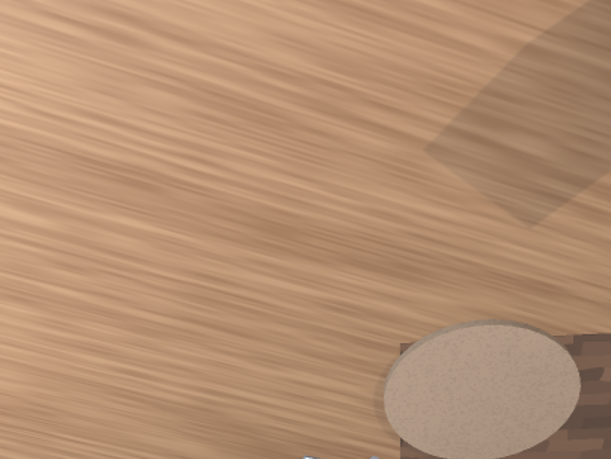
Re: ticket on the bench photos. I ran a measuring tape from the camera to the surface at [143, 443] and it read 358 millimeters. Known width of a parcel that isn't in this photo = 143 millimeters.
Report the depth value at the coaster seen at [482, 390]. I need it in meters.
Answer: 0.332
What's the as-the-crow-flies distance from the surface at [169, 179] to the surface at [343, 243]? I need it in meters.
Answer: 0.07
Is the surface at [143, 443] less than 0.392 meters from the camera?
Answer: yes
